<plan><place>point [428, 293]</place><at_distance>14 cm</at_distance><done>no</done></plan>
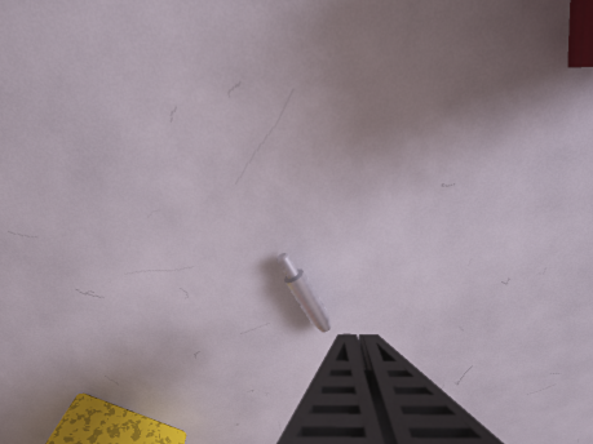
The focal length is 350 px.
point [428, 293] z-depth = 15.8 cm
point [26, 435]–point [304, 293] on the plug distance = 18.7 cm
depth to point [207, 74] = 12.1 cm
